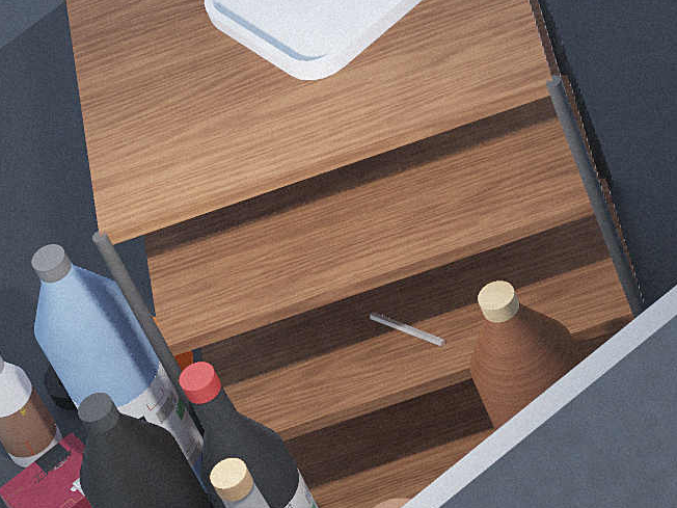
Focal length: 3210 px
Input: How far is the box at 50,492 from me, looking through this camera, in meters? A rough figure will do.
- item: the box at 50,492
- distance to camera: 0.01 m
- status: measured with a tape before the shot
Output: Roughly 3 m. The 0.01 m figure must have the wrong number or unit.
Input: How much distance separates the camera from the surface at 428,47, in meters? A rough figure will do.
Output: 2.6 m
